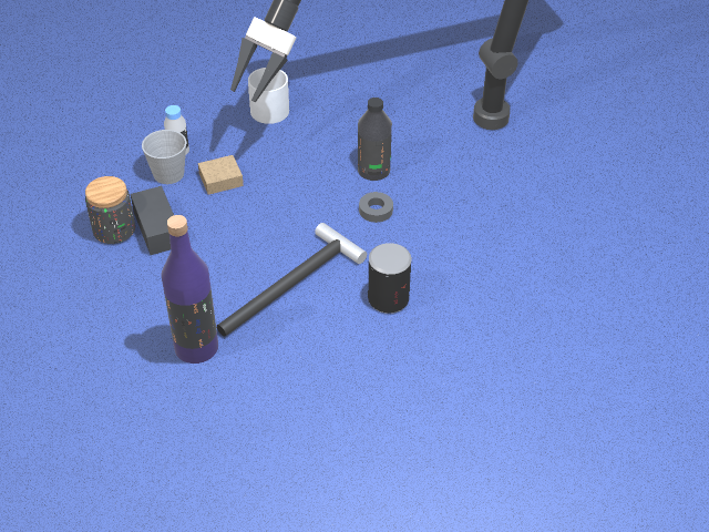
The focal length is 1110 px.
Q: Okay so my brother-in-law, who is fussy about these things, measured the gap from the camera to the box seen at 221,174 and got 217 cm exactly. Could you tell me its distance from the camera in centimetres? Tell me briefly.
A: The z-distance from the camera to the box seen at 221,174 is 217 cm.
